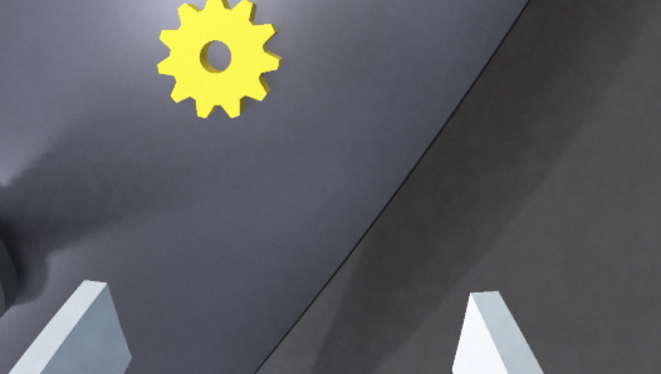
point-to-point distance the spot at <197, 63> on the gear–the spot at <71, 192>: 109 mm
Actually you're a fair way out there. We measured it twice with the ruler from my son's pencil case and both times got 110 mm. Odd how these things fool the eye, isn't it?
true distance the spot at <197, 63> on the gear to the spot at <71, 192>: 110 mm
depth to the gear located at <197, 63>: 162 mm
